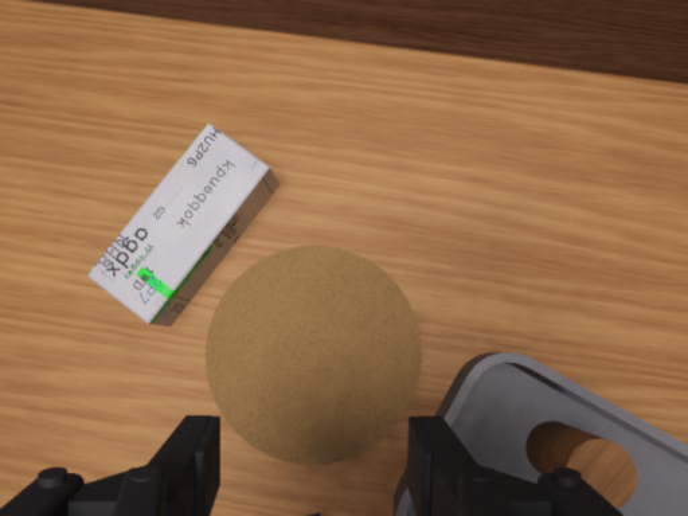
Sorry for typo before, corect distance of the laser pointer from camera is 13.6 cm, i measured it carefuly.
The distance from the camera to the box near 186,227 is 26.9 cm.
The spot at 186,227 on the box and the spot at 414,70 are 13.4 cm apart.
